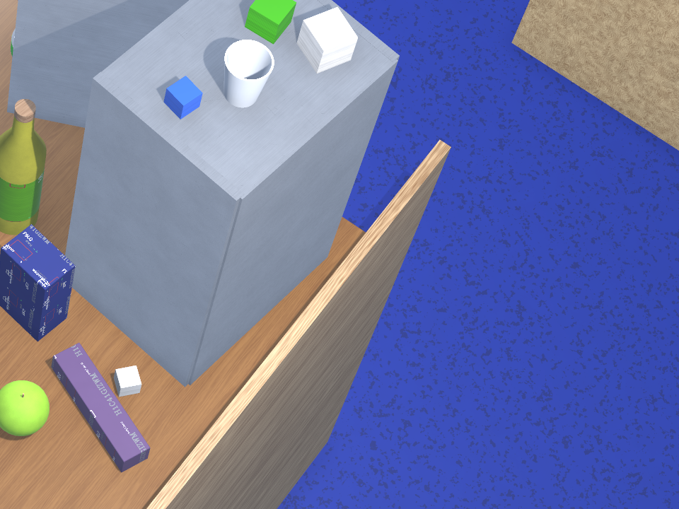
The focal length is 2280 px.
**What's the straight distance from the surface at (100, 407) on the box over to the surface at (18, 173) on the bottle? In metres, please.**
~0.36 m

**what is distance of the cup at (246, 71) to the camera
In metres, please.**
~3.02 m

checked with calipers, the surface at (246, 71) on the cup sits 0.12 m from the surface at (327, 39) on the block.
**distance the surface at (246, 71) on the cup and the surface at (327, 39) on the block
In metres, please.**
0.12 m

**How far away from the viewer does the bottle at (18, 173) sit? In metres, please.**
~3.47 m

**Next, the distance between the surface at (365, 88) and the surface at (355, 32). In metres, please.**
~0.09 m

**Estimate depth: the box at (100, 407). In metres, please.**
~3.47 m

